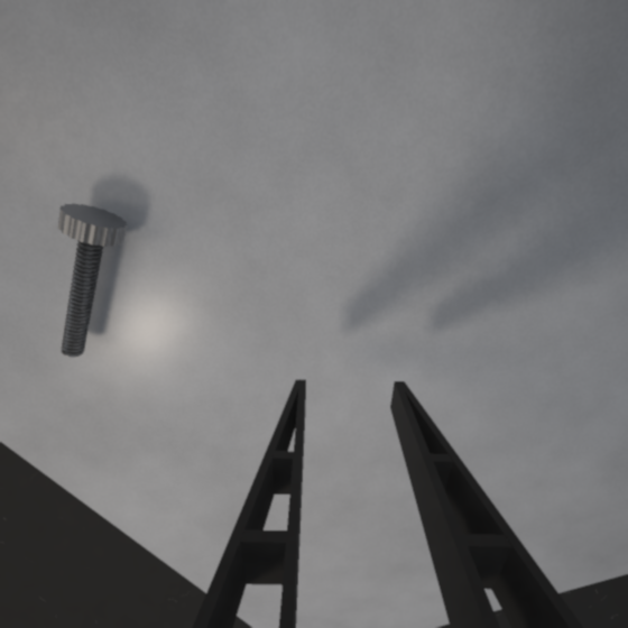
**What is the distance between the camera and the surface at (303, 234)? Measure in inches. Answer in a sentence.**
I'd say 3.6 inches.

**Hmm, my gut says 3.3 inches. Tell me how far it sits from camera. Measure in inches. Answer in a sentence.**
The depth is 3.6 inches.

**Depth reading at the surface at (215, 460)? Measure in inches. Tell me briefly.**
5.1 inches or so.

